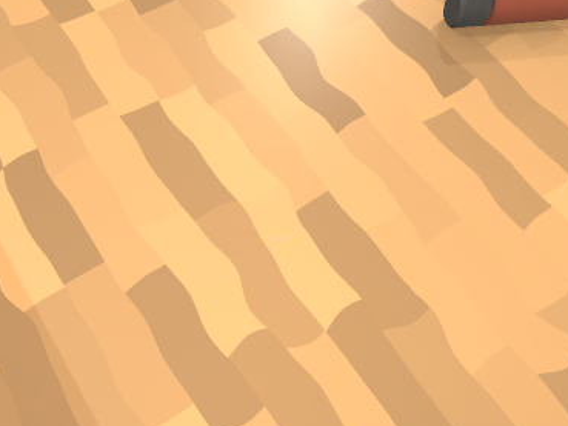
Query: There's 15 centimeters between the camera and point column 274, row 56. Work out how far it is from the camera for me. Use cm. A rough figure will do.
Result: 15 centimeters
